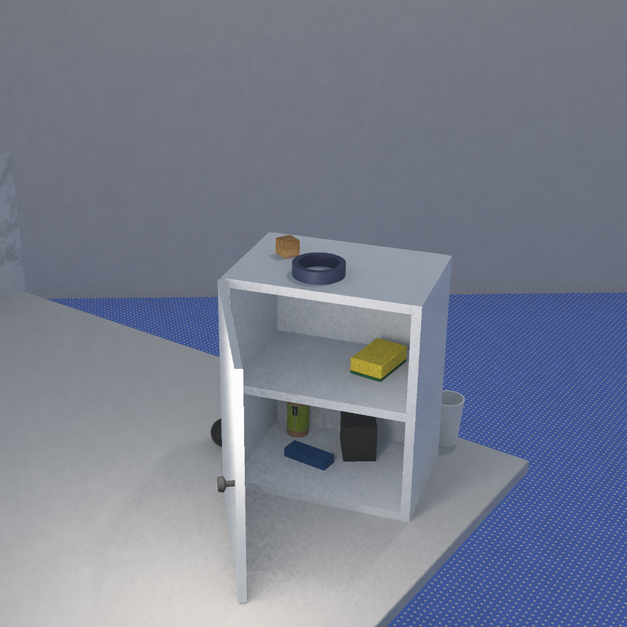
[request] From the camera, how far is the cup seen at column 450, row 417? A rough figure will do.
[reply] About 8 feet
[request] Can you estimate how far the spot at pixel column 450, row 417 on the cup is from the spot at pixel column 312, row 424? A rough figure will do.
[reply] About 1 foot
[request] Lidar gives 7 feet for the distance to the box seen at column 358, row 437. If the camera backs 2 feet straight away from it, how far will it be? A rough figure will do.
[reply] 9 feet
